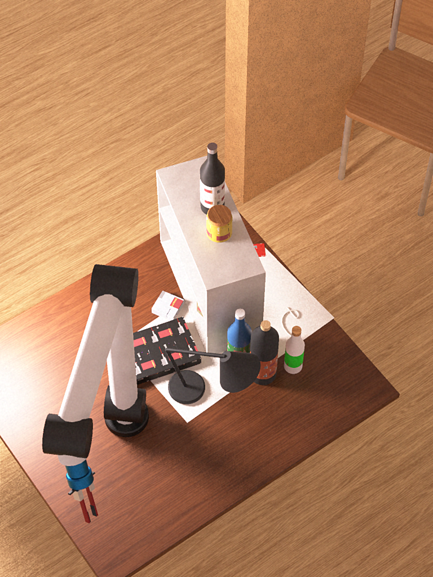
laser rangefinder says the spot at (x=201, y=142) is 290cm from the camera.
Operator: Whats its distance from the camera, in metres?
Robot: 2.9m
